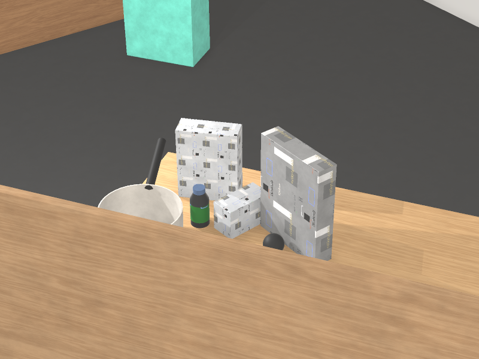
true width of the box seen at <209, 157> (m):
0.16
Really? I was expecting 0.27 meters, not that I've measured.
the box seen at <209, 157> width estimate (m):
0.16
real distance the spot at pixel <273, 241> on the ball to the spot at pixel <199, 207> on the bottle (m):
0.21
